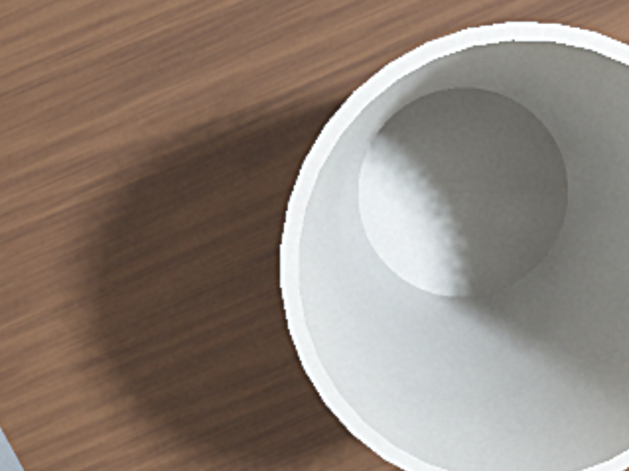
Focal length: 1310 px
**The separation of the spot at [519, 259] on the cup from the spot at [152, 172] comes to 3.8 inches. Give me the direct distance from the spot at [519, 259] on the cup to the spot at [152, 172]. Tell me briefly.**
Straight line: 3.8 inches.

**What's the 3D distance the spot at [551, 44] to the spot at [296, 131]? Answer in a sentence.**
I get 4.7 inches.

